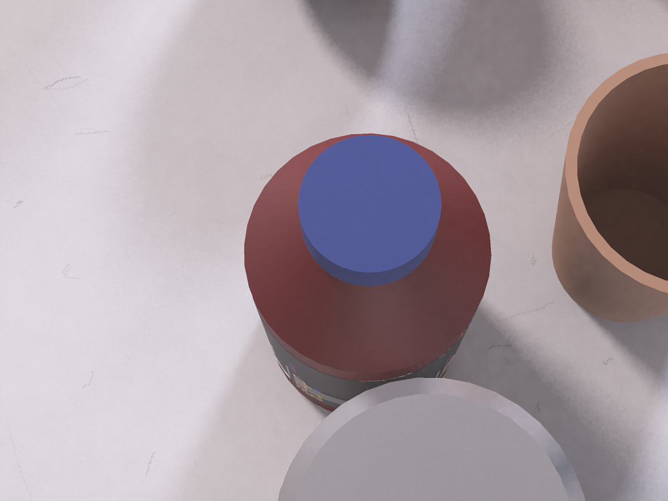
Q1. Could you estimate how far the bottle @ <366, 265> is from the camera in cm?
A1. Looks like 25.4 cm.

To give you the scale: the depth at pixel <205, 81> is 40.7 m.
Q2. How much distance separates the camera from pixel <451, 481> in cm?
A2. Its depth is about 25.4 cm.

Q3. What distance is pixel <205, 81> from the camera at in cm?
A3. It looks closer to 40.7 cm, so I'd double-check that 40.7 m.

